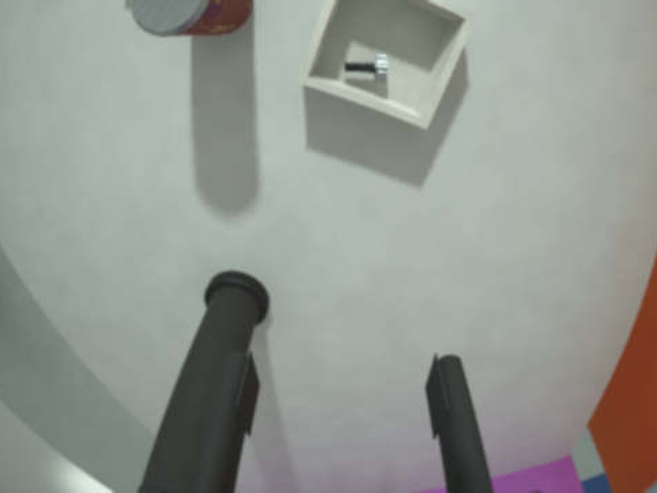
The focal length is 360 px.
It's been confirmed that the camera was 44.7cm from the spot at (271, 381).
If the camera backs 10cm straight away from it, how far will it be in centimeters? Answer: 54.7cm
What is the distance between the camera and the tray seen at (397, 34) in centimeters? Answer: 22.7cm
